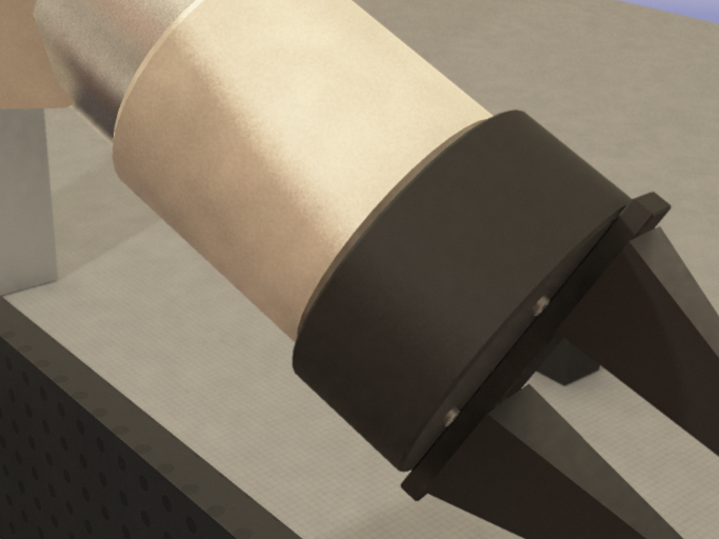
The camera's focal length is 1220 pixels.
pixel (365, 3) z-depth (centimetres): 464.7
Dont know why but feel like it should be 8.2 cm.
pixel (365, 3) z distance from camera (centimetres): 464.7
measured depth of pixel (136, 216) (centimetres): 268.8
